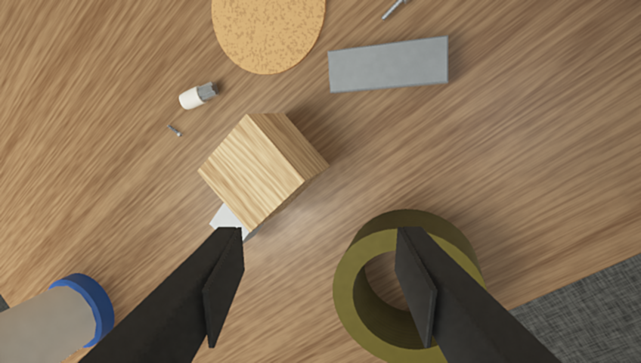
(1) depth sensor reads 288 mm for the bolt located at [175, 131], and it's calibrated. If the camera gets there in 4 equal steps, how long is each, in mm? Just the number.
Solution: 72
